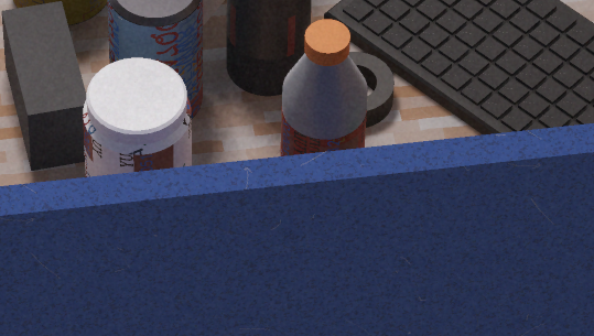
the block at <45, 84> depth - 2.29 m
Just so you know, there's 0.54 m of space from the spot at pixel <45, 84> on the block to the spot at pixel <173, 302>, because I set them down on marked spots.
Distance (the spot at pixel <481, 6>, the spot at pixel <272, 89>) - 0.19 m
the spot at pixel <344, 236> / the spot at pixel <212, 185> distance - 0.1 m
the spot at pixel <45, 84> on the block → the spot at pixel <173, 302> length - 0.54 m
